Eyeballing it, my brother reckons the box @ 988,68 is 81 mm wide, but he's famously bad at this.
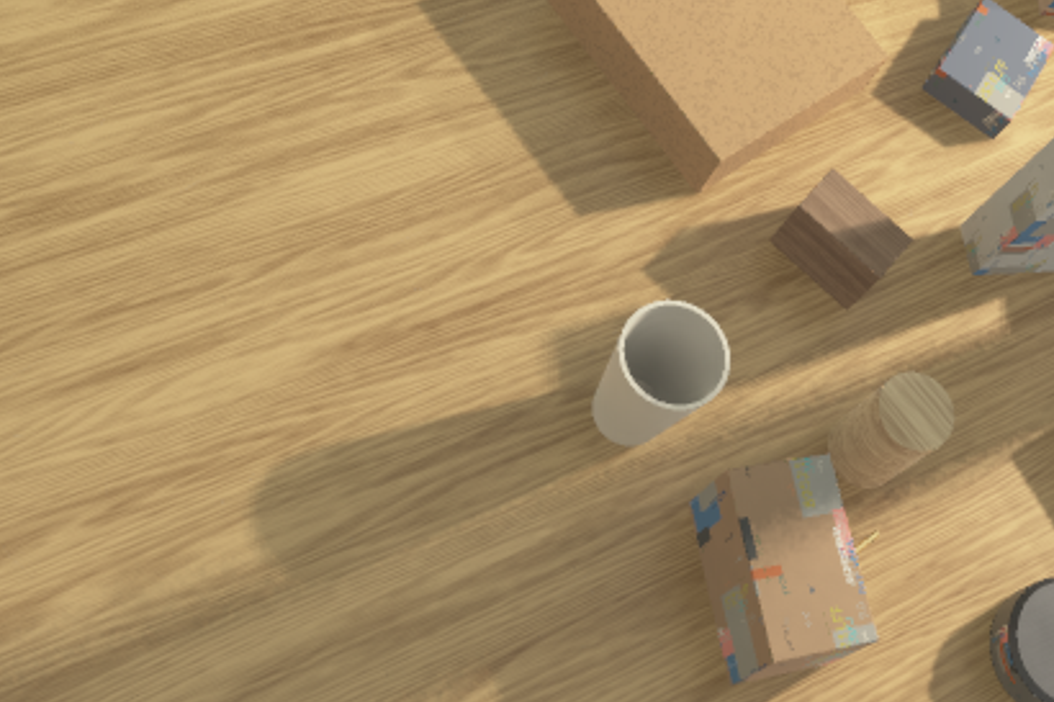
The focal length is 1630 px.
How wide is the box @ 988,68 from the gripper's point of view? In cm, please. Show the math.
Depth ~ 120.0 cm
Edge pixels: (953, 43), (1027, 93)
Apparent size = sqrt((1027 - 953)**2 + (93 - 43)**2) = 89 px
Real size = depth * apparent size / focal length = 120.0 * 89 / 1630 = 6.6 cm
